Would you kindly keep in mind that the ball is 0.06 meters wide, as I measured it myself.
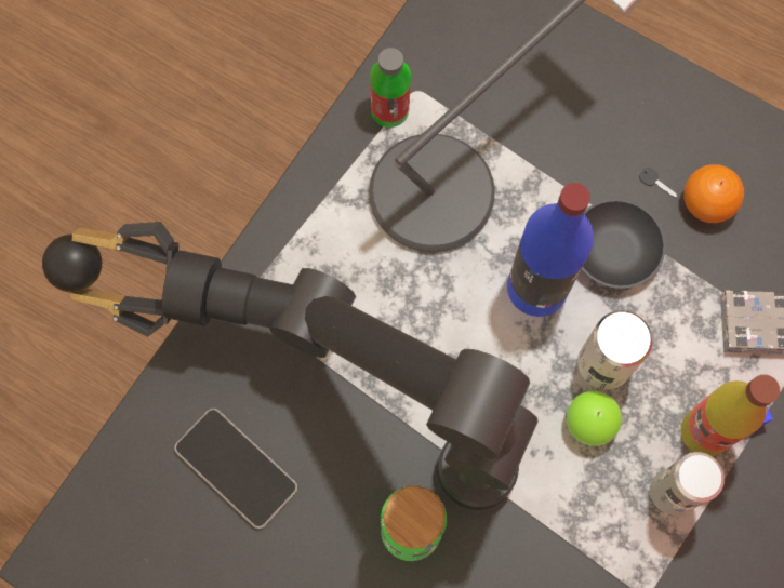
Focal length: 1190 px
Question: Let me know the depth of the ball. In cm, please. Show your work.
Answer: True span = 6.0 cm, as given
Endpoints: (45, 252), (98, 277)
Span in pixels = sqrt((98 - 45)**2 + (277 - 252)**2) = 59 px
Distance = focal length * true span / span in pixels = 1190 * 6.0 / 59 = 121.0 cm
